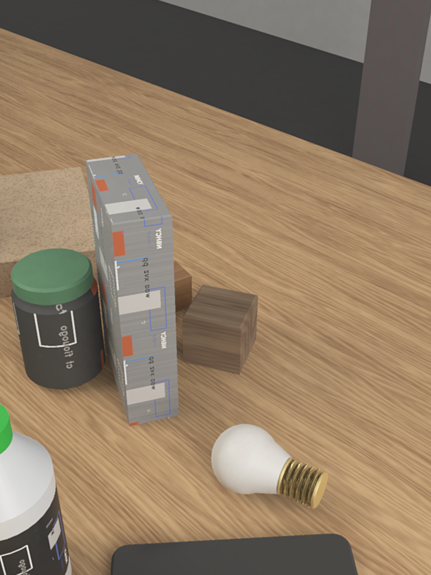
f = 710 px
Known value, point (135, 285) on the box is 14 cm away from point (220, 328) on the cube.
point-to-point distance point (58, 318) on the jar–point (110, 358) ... 9.2 cm.
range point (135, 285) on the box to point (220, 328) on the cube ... 14 cm.
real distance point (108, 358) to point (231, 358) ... 12.7 cm.
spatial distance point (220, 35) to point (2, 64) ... 350.9 cm.
